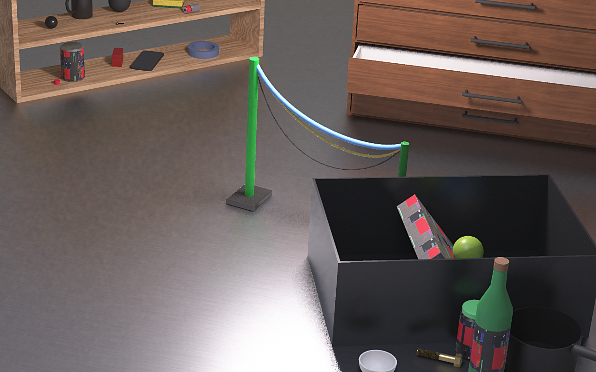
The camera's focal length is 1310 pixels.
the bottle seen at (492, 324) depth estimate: 2.7m
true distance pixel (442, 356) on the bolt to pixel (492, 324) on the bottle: 0.2m
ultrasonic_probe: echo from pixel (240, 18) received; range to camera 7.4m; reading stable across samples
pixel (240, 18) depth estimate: 7.4m
